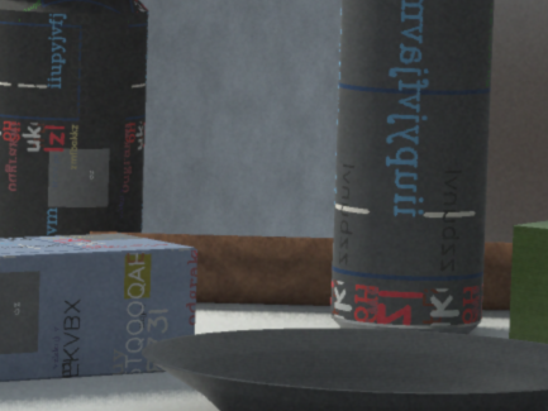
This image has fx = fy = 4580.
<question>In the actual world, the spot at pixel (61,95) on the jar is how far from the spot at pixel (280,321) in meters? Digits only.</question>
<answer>0.13</answer>
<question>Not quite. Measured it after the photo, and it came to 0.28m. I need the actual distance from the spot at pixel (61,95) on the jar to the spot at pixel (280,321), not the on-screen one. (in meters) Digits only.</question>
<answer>0.28</answer>
